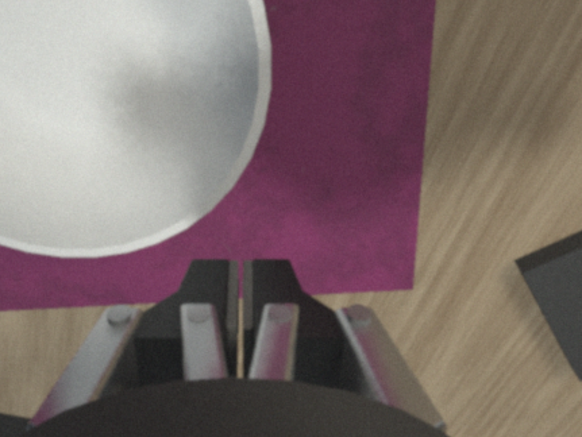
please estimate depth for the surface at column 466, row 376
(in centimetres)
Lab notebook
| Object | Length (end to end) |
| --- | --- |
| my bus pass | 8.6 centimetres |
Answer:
Roughly 23.4 centimetres
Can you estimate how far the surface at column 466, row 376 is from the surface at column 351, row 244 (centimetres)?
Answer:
Roughly 8.8 centimetres
